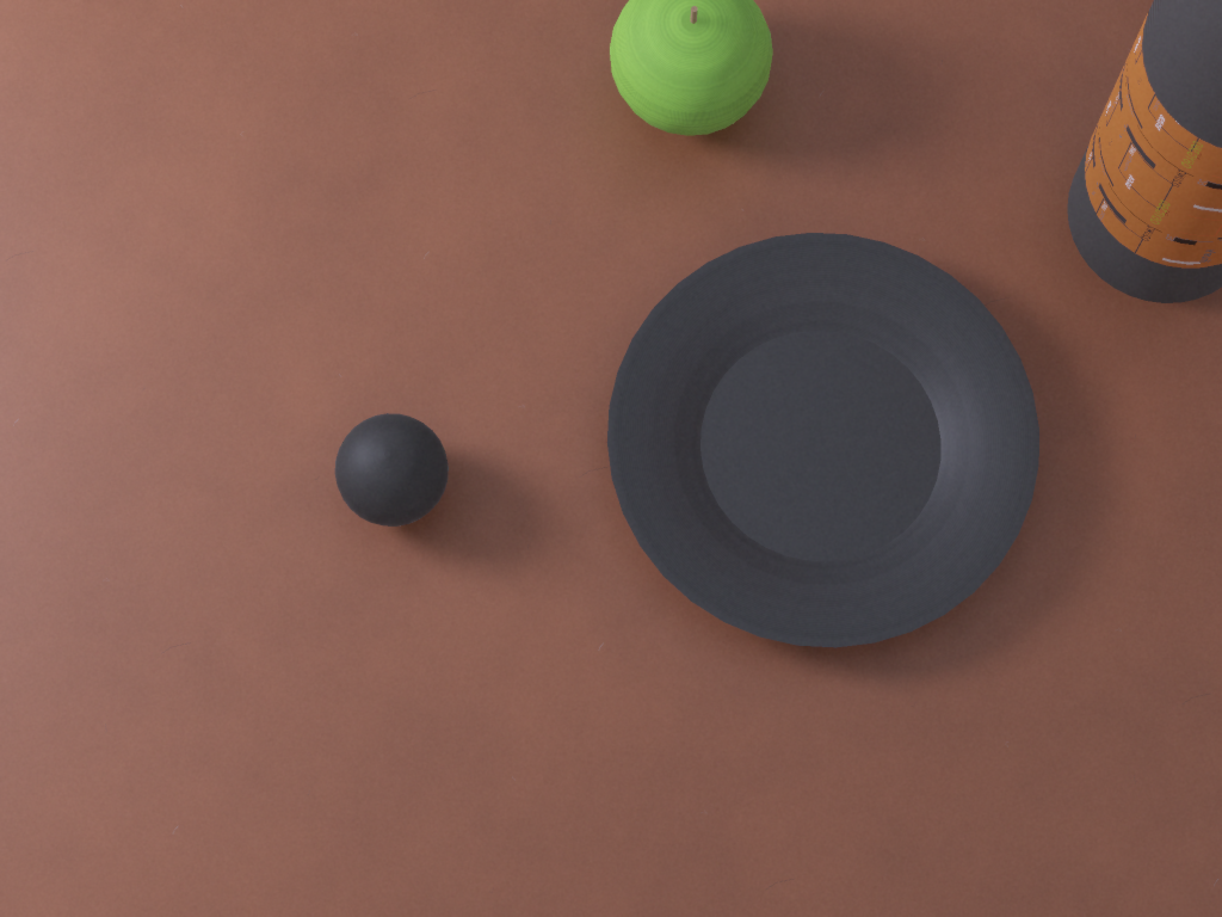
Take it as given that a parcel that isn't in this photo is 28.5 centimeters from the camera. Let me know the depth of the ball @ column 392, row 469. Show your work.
Real span ≈ 4.2 cm
Edge pixels: (335, 469), (448, 469)
Apparent span = 448 − 335 = 113 px
Focal length ≈ 2580 px
Depth = focal length × real span / apparent span = 2580 × 4.2 / 113 = 95.9 cm
